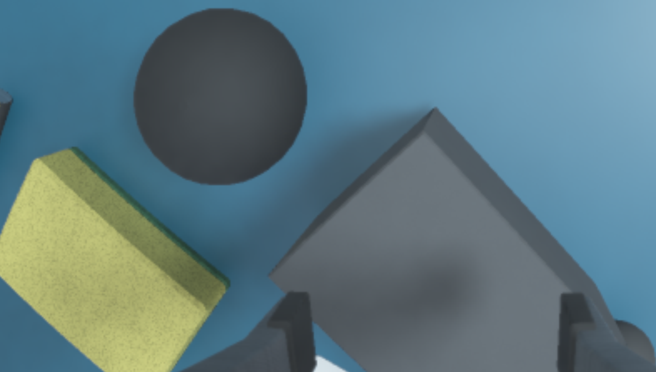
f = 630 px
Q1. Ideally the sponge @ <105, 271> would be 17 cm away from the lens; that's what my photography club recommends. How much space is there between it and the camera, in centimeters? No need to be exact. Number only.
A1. 27

